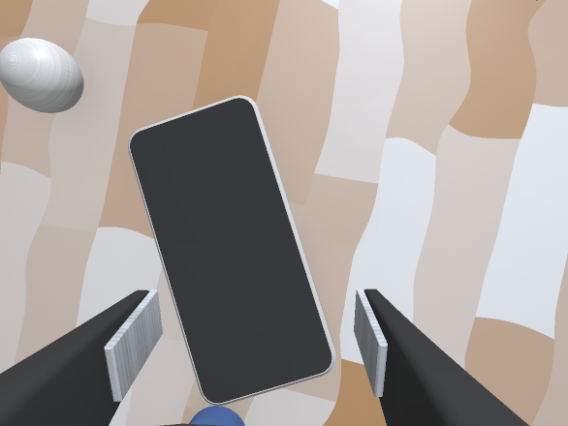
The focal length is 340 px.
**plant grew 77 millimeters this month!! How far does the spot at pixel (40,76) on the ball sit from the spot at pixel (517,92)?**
225 millimeters

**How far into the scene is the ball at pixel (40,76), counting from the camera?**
162 millimeters

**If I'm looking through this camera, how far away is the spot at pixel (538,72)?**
166 millimeters

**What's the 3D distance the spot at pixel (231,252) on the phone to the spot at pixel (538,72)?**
176 millimeters

